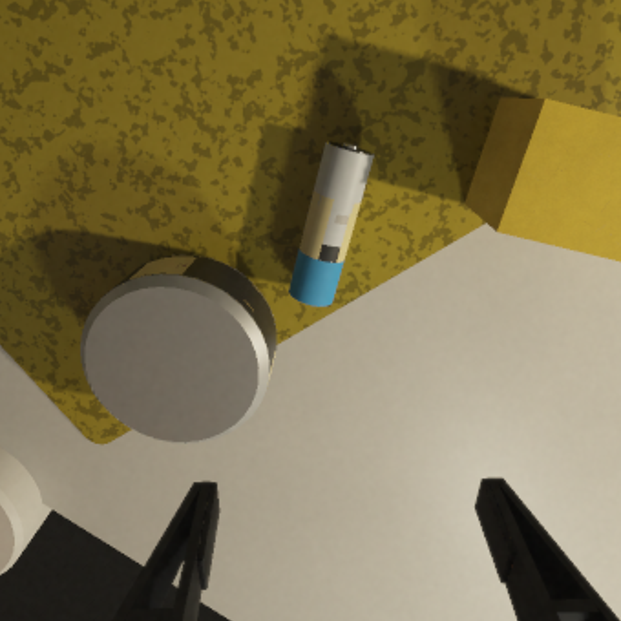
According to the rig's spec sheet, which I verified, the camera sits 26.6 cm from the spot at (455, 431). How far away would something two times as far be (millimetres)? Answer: Going by the figure you gave, it's 532 millimetres.
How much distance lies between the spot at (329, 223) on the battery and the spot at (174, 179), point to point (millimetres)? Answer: I get 76 millimetres.
